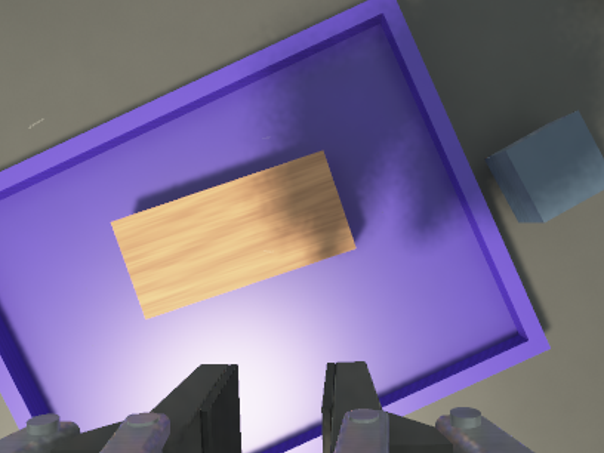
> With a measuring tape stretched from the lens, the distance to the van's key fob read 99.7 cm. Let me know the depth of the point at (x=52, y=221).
~24.4 cm
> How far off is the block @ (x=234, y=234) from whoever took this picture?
~21.8 cm
